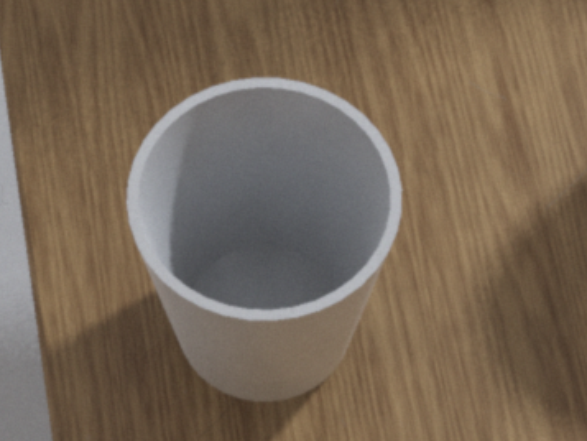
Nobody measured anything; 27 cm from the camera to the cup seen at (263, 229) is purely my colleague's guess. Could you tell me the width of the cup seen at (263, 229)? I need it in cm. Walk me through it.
Distance from the camera ≈ 68.9 cm
Edges: (128, 179), (373, 283)
Apparent size = √((373 - 128)² + (283 - 179)²) = 266 px
Focal length ≈ 2570 px
Real size = distance from the camera × apparent size / focal length = 68.9 × 266 / 2570 = 7.1 cm
